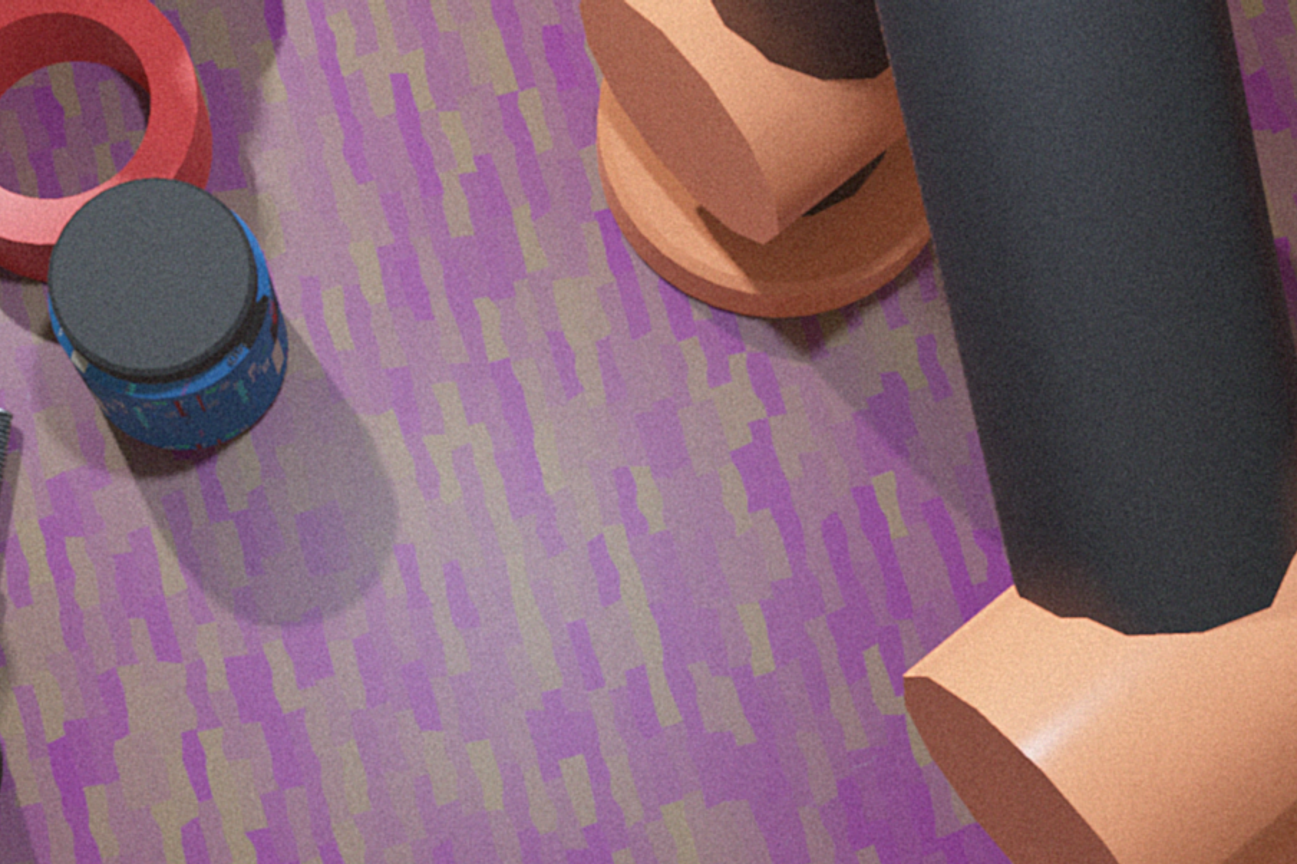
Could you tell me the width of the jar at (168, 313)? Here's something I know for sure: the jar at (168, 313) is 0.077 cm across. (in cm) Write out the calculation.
0.077 cm can't be right, so I'll go by the picture.
Depth ~ 93.4 cm
Edges: (69, 357), (267, 269)
Size in pixels = sqrt((267 - 69)**2 + (357 - 269)**2) = 217 px
Focal length ~ 2620 px
Real size = depth * size in pixels / focal length = 93.4 * 217 / 2620 = 7.7 cm
